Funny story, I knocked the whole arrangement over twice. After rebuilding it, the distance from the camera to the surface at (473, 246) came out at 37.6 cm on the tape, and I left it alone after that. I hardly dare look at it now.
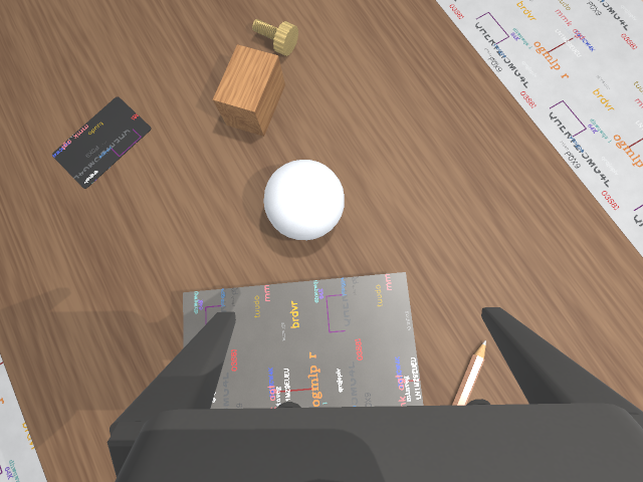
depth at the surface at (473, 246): 37.6 cm
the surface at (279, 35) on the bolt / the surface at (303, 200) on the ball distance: 18.3 cm
